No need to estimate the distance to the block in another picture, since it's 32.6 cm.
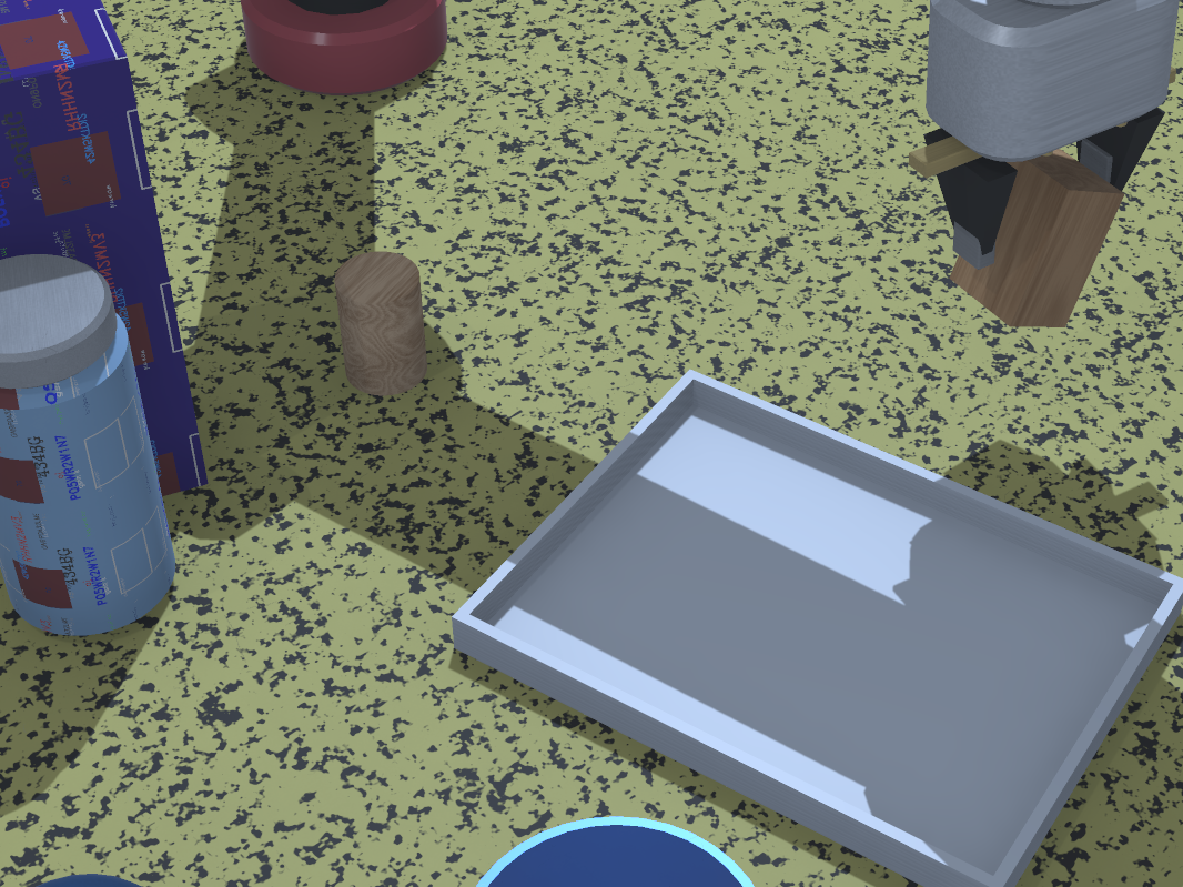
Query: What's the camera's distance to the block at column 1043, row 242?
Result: 76.8 cm.
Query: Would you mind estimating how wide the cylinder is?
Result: 3.3 cm.
